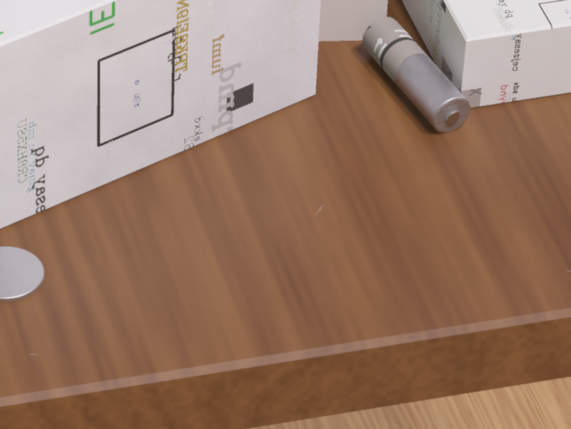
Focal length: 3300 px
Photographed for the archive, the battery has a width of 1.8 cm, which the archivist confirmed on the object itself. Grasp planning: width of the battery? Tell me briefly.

1.8 cm wide.

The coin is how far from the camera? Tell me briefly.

Depth: 133.9 cm.

